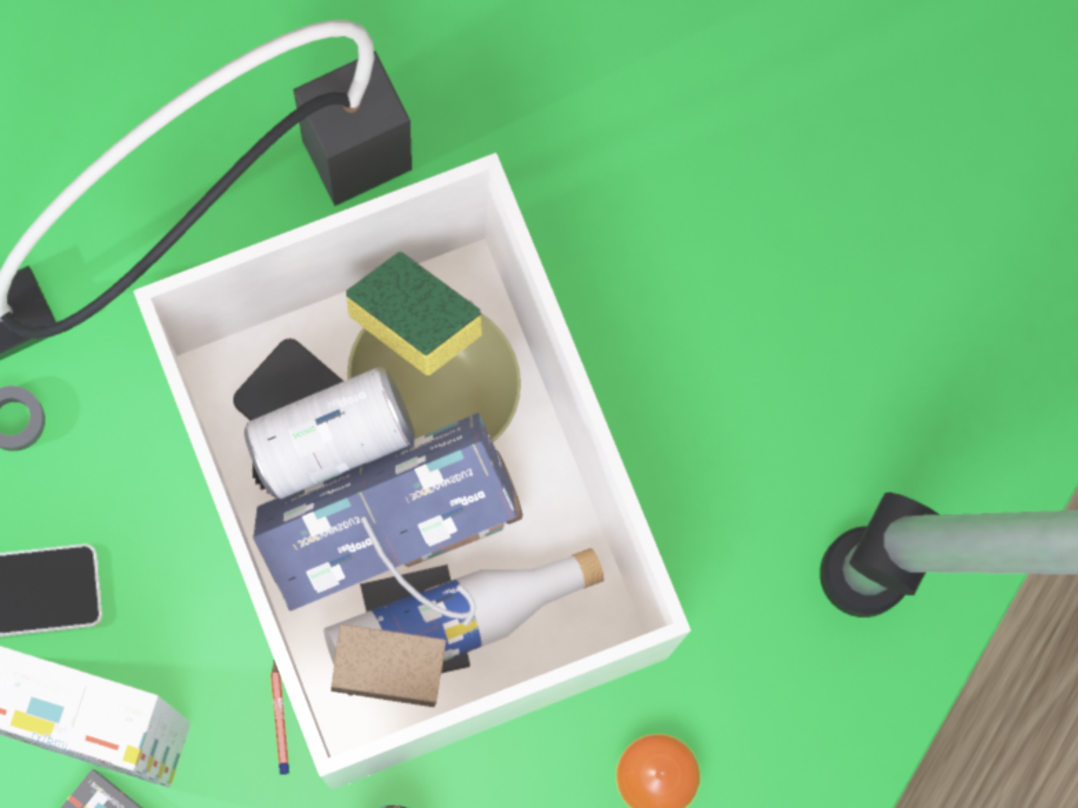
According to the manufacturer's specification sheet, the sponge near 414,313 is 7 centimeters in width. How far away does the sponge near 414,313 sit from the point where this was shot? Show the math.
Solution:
True size = 7.0 cm (from the question)
Endpoints: (389, 345), (439, 279)
Apparent size = sqrt((439 - 389)^2 + (345 - 279)^2) = 83 px
Focal length: about 2730 px
Distance = focal length * true size / apparent size = 2730 * 7.0 / 83 = 230.2 cm
